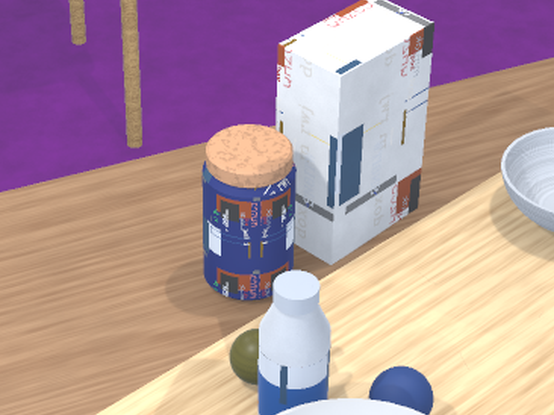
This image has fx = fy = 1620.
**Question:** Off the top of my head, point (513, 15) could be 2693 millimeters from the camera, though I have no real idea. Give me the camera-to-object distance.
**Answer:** 3345 millimeters

